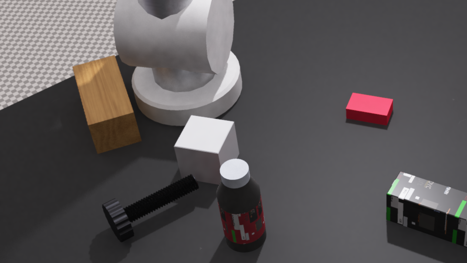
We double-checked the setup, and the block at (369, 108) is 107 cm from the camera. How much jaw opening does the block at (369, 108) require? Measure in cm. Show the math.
Depth = 107.0 cm (from the question)
Opposite edges: (367, 121), (371, 95)
Size in pixels = sqrt((371 - 367)^2 + (121 - 95)^2) = 26 px
Focal length: about 830 px
Actual size = depth * size in pixels / focal length = 107.0 * 26 / 830 = 3.4 cm
